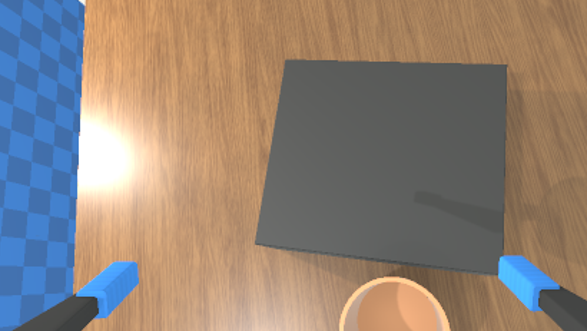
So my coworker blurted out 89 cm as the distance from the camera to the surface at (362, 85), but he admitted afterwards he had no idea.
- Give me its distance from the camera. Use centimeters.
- approximately 34.6 cm
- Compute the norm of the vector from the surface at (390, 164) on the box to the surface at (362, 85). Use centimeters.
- approximately 7.3 cm
